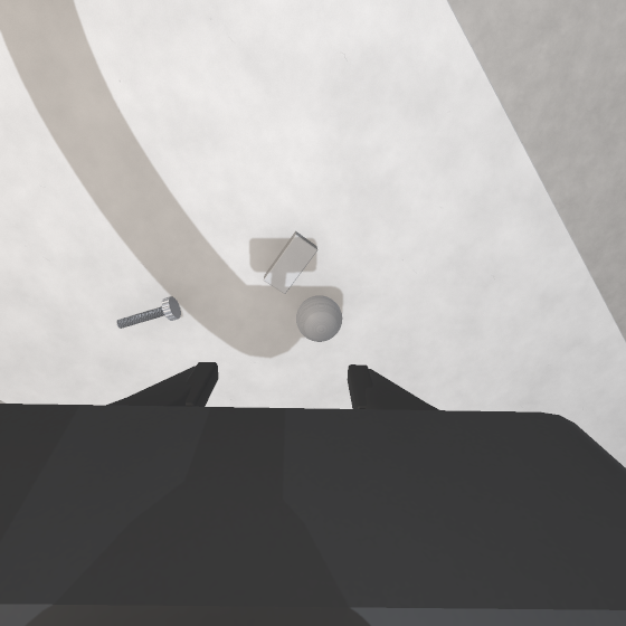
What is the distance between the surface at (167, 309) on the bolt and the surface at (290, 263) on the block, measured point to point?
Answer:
Roughly 154 mm in a straight line.
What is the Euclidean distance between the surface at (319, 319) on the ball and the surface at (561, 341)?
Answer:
371 mm
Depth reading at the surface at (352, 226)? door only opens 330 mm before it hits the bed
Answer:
Roughly 401 mm from the viewpoint.
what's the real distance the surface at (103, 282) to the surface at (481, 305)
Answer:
~482 mm
